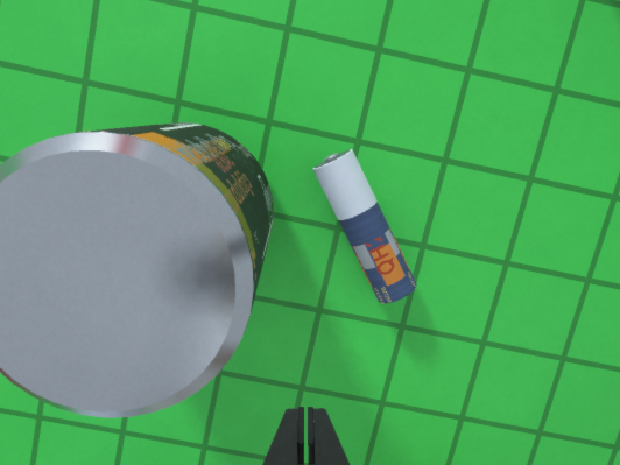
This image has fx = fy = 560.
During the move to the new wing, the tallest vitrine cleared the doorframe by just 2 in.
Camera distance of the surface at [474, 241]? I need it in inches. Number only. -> 9.8
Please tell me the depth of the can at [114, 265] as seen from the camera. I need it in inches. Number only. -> 5.3
